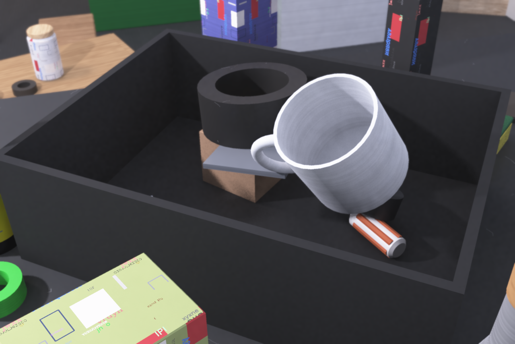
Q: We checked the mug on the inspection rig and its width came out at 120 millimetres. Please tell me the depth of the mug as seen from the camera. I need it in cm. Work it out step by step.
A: Actual size ~ 12.0 cm (from the question)
Endpoints: (286, 102), (397, 189)
Size in the image = sqrt((397 - 286)**2 + (189 - 102)**2) = 141 px
Focal length ~ 620 px
Distance = focal length * actual size / size in the image = 620 * 12.0 / 141 = 52.8 cm
